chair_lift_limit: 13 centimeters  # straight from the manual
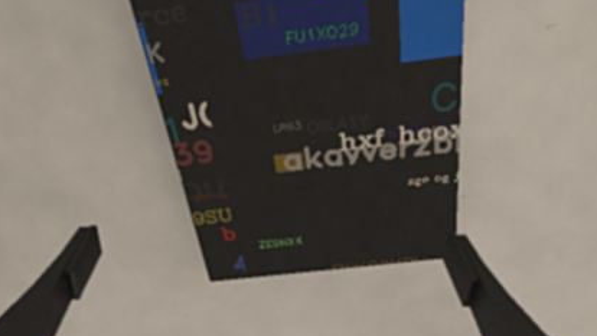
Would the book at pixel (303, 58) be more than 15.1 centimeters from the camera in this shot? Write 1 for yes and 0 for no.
1
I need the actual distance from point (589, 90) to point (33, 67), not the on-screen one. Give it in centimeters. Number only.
26.3
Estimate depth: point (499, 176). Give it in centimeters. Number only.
25
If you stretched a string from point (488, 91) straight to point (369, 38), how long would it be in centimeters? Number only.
6.8
